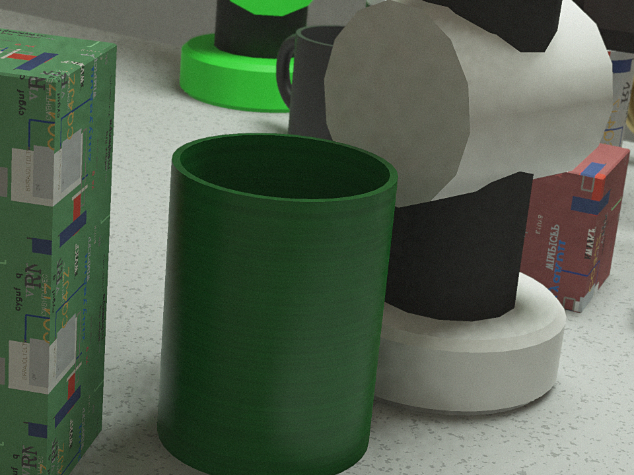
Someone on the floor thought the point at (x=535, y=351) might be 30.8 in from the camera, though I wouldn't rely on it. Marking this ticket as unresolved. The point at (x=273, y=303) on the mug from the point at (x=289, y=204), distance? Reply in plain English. Close to 1.5 in.
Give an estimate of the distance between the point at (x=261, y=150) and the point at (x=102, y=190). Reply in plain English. Straight line: 3.2 in.
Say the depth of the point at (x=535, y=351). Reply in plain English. 23.7 in, roughly.
